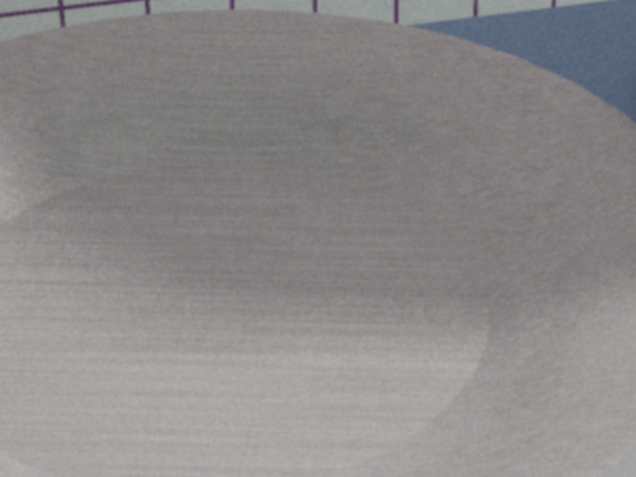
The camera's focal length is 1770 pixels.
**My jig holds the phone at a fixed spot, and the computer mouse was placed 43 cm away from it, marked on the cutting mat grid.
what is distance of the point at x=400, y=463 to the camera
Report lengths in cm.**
Maybe 31.1 cm.

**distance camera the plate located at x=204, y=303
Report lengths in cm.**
I'd estimate 35.7 cm.

